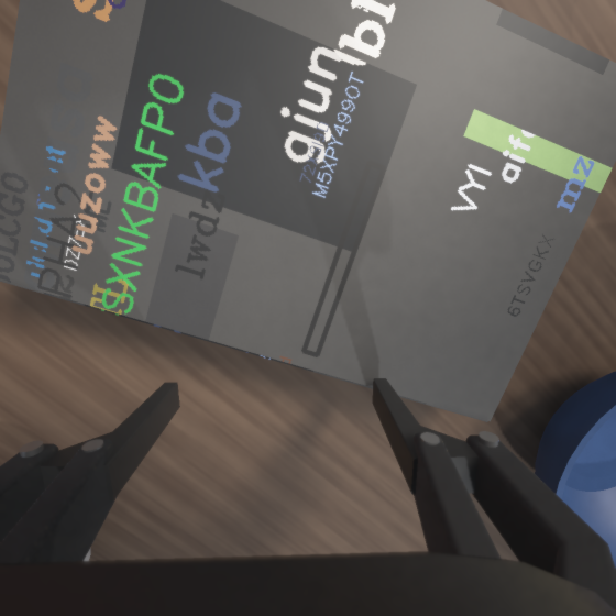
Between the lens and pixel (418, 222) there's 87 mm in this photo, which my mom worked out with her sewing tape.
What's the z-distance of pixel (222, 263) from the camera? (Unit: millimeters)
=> 86 mm
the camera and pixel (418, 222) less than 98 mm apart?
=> Yes
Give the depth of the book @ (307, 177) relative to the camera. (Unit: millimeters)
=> 83 mm
